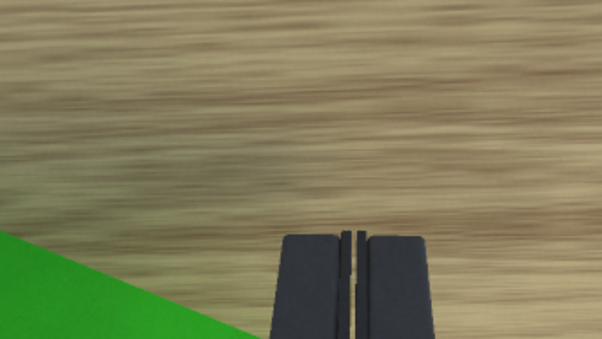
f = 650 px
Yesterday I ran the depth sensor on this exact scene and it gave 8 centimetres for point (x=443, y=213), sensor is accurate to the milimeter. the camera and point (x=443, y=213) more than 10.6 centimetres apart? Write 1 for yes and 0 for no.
0
